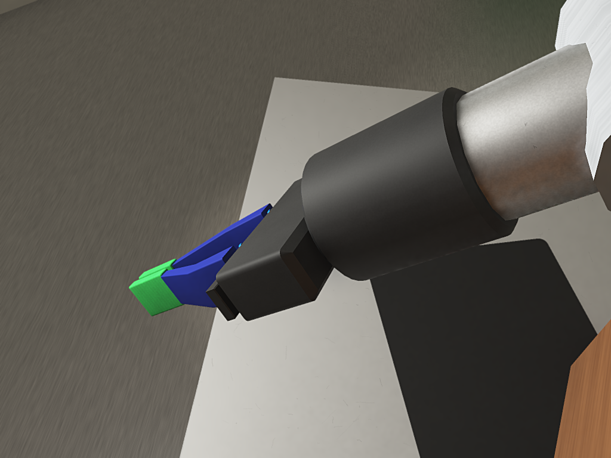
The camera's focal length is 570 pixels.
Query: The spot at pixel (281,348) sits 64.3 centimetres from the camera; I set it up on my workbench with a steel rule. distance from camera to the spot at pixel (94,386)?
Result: 144.5 centimetres
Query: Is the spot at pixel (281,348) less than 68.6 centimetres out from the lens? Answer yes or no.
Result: yes
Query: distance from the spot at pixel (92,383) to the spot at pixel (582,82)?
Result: 148 centimetres
